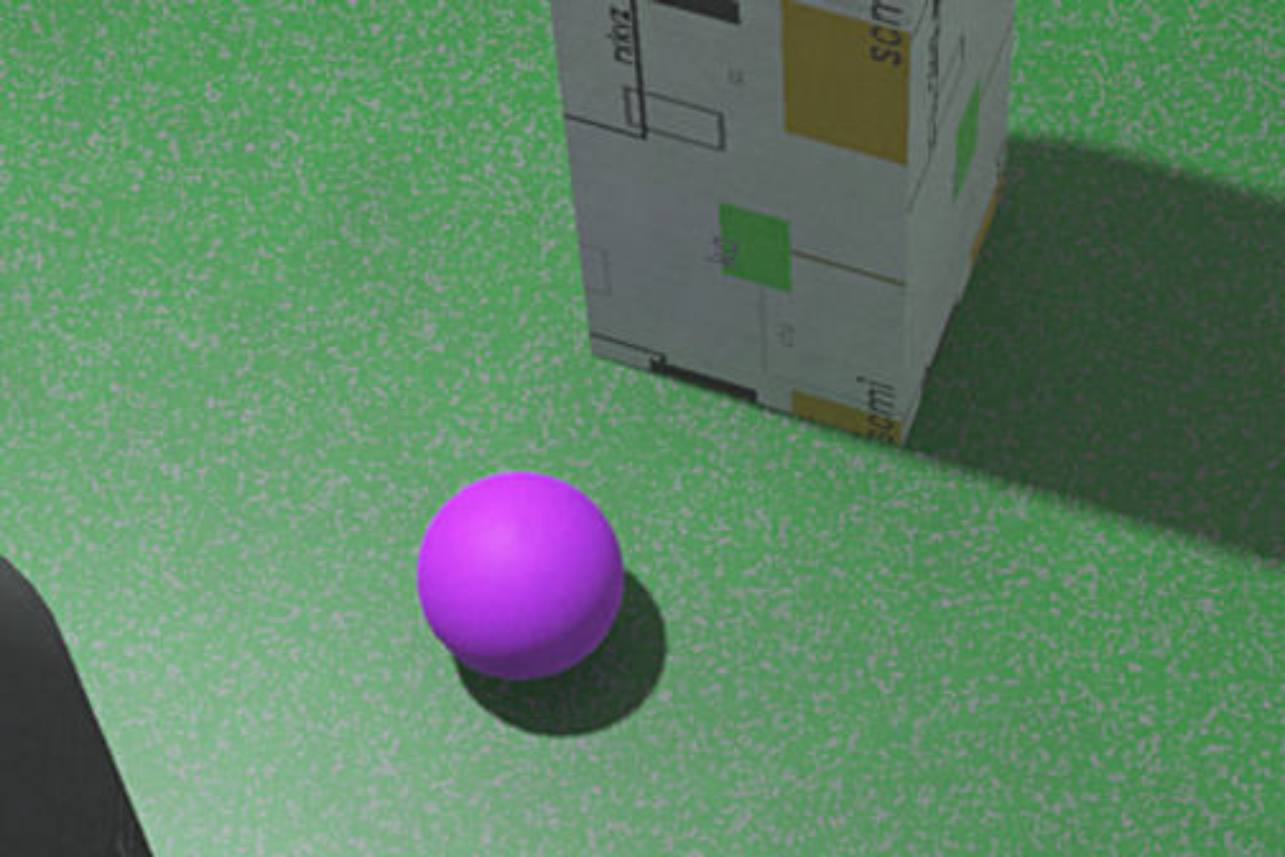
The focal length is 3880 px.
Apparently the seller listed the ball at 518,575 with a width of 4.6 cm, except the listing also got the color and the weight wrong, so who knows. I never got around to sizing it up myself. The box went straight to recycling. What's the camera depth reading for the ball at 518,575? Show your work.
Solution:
Actual size ≈ 4.1 cm
Edge pixels: (430, 530), (610, 621)
Apparent size = sqrt((610 - 430)^2 + (621 - 530)^2) = 202 px
Distance = focal length * actual size / apparent size = 3880 * 4.1 / 202 = 78.8 cm
